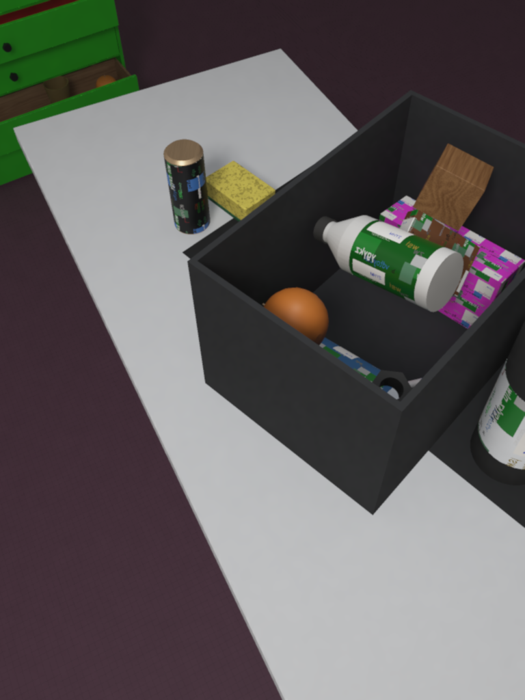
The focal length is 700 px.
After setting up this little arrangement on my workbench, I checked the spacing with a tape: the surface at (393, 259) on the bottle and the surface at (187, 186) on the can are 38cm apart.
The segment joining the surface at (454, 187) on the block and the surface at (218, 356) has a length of 35.9cm.
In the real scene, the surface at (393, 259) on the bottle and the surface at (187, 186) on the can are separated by 38cm, point to point.
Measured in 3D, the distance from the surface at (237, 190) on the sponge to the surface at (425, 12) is 282.6cm.
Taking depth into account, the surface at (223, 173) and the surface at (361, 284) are 30.5cm apart.
